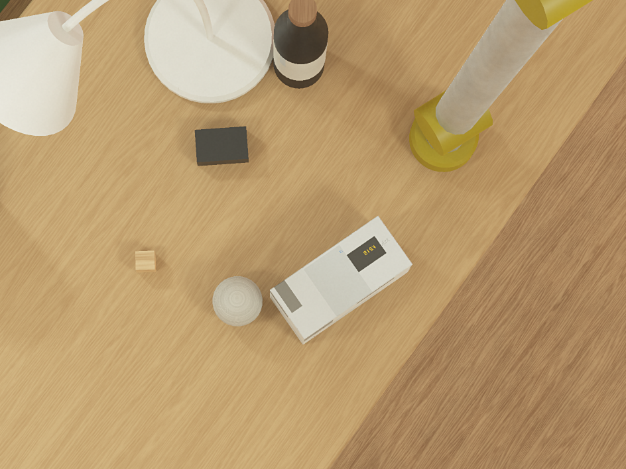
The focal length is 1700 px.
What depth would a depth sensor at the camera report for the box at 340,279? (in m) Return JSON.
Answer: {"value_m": 1.89}
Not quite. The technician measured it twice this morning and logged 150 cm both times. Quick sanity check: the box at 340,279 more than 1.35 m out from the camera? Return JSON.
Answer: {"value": true}
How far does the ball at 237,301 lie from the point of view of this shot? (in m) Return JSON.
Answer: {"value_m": 1.51}
